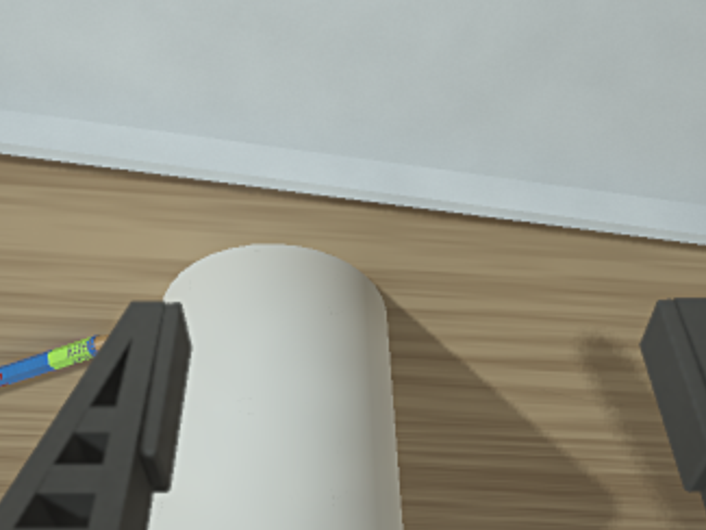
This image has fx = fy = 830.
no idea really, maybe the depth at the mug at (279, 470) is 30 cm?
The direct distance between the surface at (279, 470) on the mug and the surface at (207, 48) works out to 11 cm.
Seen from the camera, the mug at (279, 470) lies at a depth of 21 cm.
